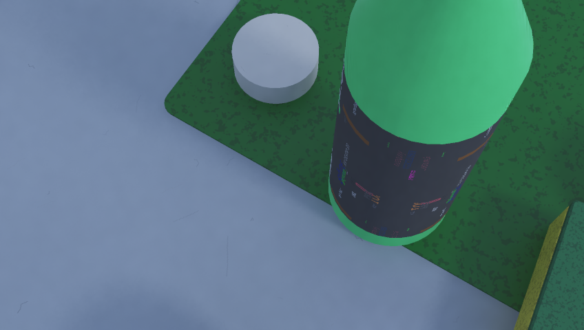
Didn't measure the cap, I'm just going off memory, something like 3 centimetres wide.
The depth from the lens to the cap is 43 centimetres.
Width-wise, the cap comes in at 5 centimetres.
